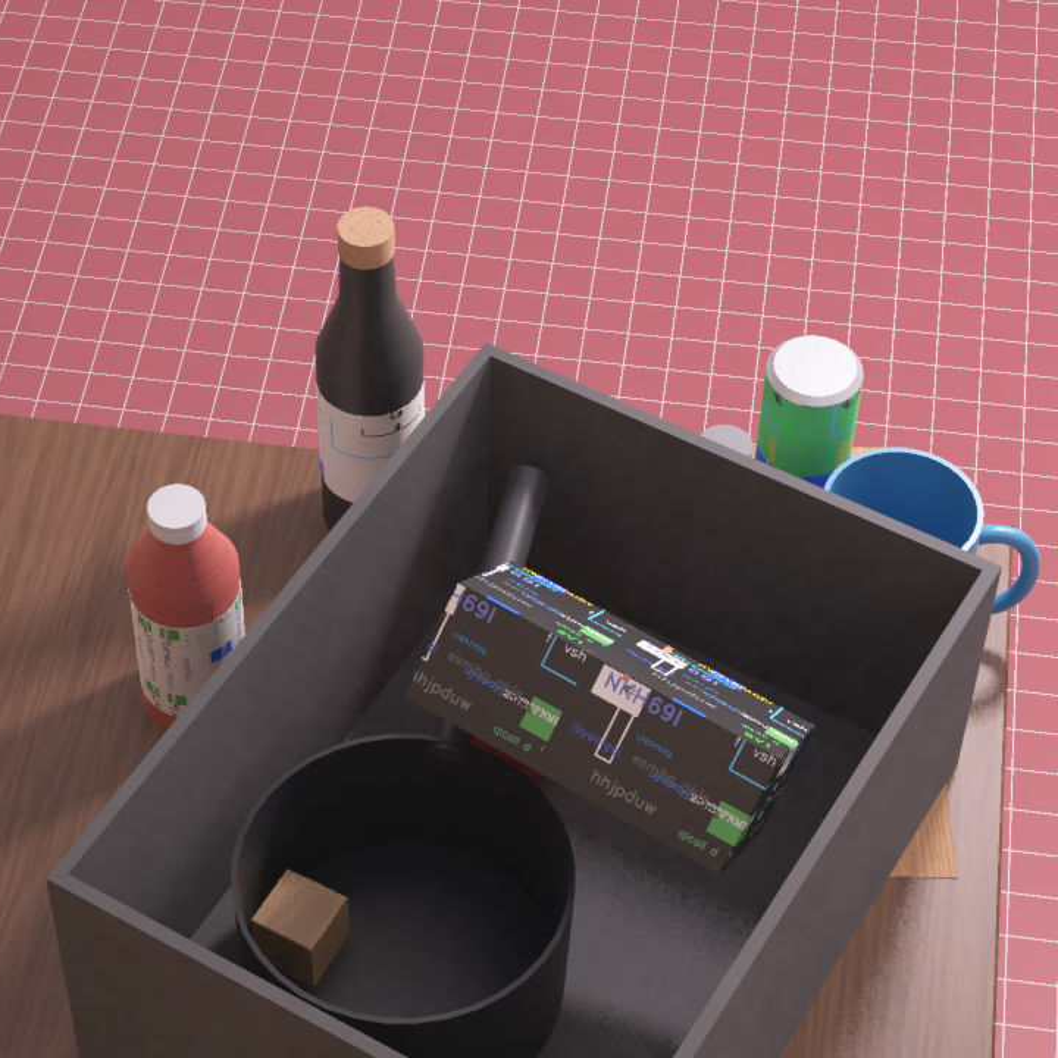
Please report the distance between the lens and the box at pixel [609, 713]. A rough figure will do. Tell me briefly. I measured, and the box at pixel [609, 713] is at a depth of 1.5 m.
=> It's 1.5 m away.
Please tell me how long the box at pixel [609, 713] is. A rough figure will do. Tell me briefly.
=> 0.2 m.
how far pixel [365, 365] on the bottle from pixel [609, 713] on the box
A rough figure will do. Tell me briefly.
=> Straight line: 0.3 m.
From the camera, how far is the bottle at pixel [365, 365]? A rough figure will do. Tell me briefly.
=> That's 1.7 m.
